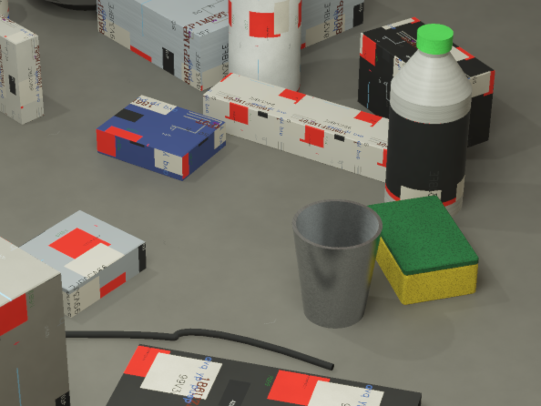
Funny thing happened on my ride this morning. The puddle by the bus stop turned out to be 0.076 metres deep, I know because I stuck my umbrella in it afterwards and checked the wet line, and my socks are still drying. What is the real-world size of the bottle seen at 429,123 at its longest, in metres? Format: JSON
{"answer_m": 0.15}
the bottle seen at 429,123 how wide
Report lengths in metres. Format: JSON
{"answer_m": 0.07}
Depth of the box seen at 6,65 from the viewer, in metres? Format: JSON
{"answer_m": 1.64}
